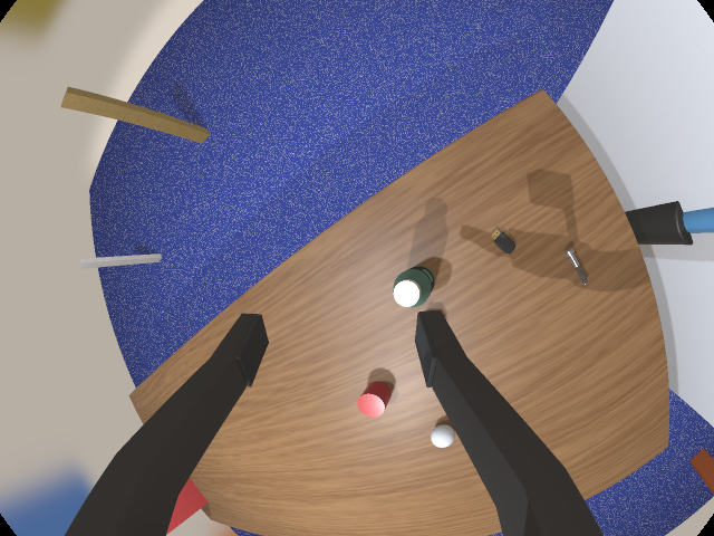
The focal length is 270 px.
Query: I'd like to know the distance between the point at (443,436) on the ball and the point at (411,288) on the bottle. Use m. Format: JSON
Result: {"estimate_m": 0.281}
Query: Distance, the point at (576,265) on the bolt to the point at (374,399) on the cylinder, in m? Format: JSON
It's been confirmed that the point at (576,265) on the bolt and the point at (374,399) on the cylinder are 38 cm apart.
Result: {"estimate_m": 0.38}
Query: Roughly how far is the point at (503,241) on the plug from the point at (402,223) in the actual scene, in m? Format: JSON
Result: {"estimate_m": 0.158}
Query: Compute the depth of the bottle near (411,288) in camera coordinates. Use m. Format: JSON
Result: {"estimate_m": 0.295}
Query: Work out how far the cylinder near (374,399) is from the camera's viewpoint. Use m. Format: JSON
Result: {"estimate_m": 0.402}
